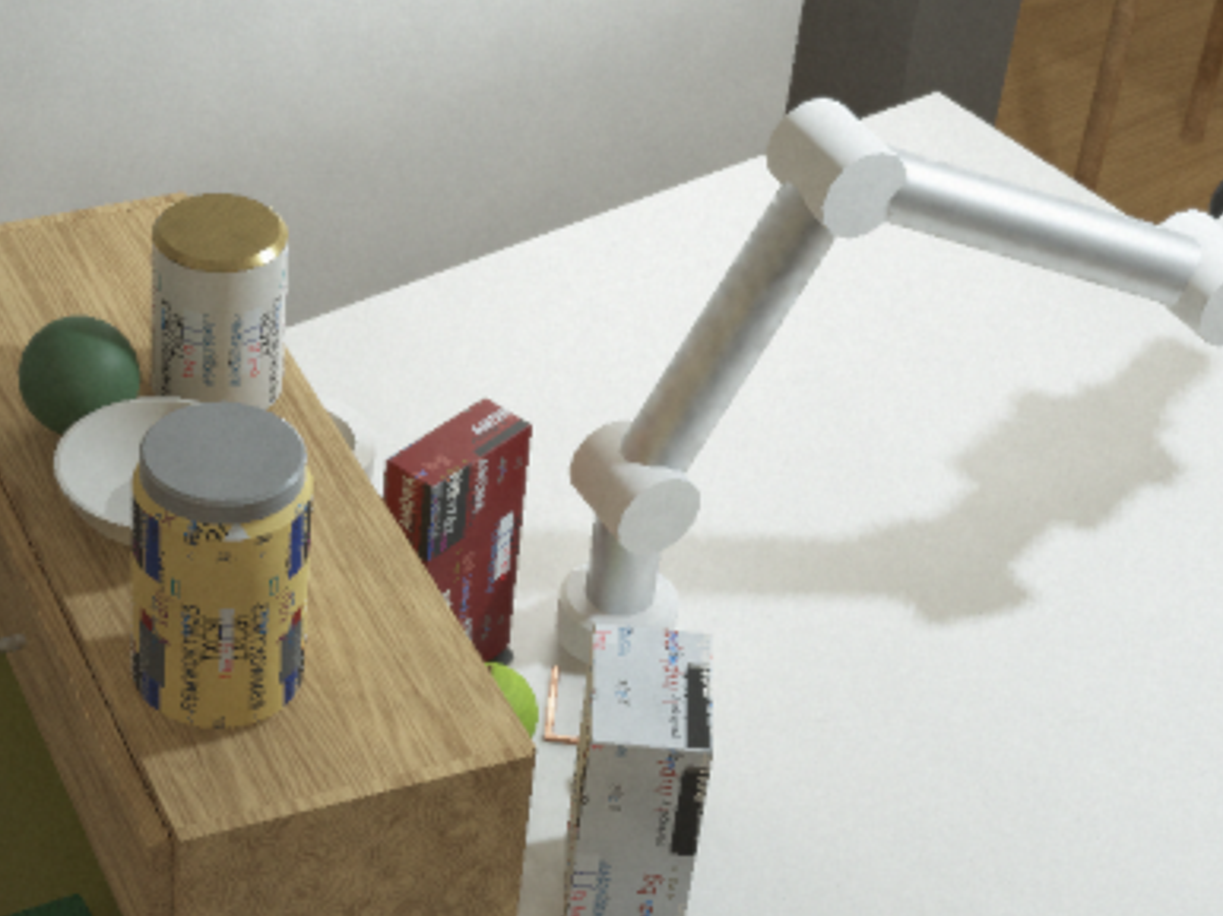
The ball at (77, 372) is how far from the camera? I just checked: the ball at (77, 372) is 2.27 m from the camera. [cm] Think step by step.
Depth ≈ 227.0 cm (from the question)
Answer: 227.0 cm
